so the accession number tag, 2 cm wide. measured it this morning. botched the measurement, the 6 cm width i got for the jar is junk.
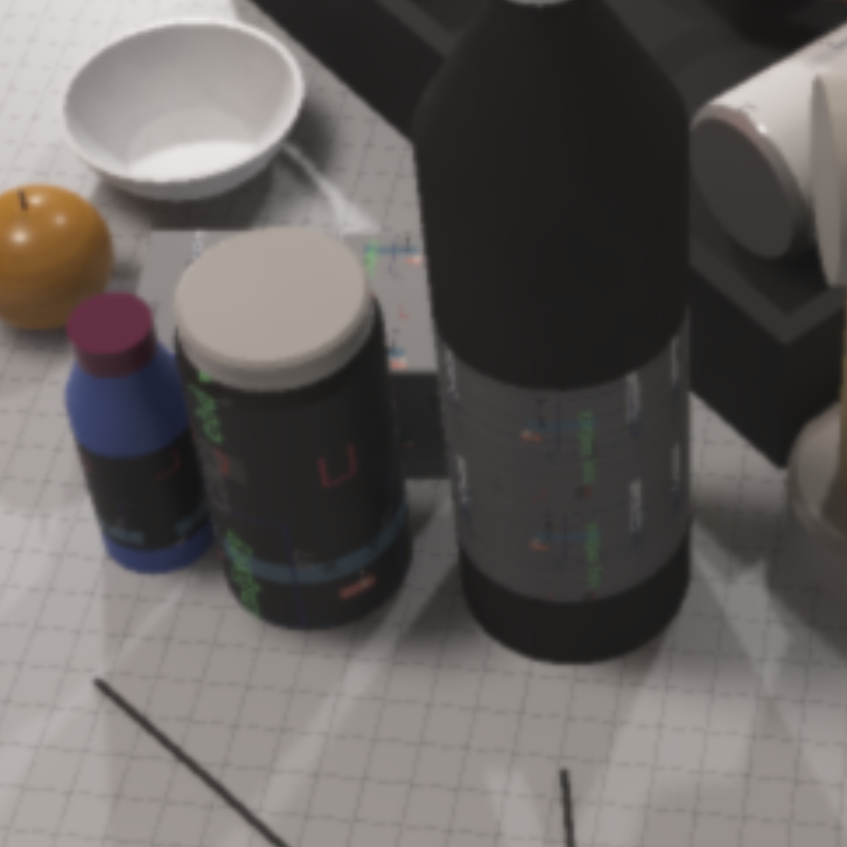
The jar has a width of 7 cm.
